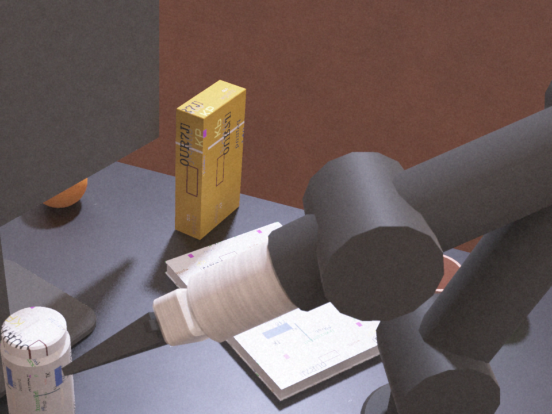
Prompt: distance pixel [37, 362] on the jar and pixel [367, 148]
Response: approximately 0.849 m

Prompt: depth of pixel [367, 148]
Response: approximately 1.548 m

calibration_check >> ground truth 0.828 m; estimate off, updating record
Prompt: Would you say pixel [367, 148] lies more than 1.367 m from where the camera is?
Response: no

